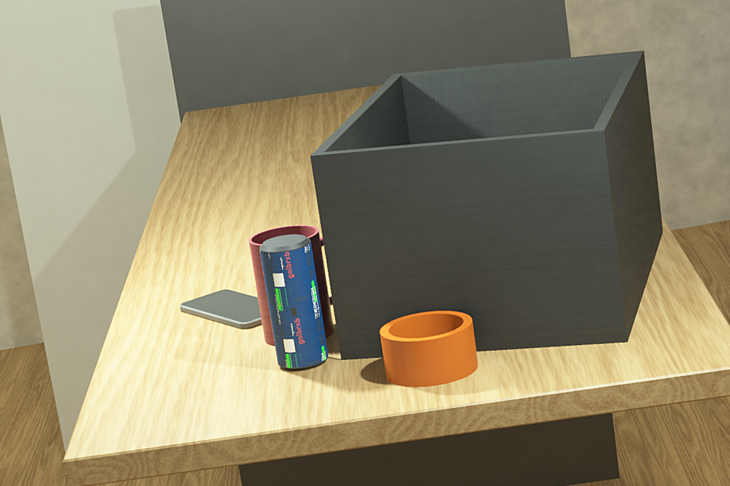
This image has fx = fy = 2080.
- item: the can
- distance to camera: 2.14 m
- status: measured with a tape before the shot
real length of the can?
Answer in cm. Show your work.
Distance = 214.0 cm (given)
Edge pixels: (283, 235), (304, 369)
Apparent span = sqrt((304 - 283)**2 + (369 - 235)**2) = 136 px
True span = distance * apparent span / focal length = 214.0 * 136 / 2080 = 14.0 cm
